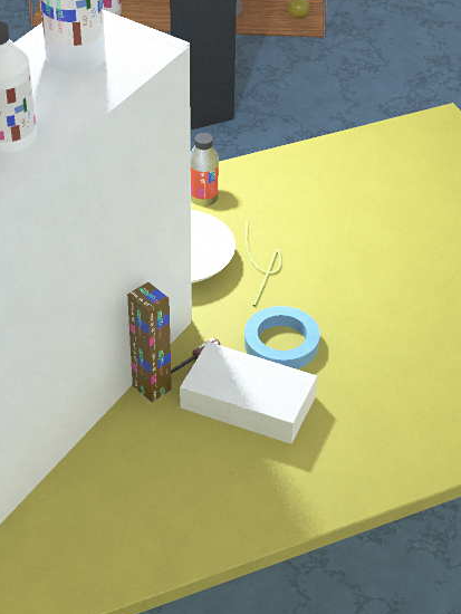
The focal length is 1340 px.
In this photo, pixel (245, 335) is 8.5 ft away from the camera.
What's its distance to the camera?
8.5 ft

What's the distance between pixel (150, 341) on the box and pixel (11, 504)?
1.2 ft

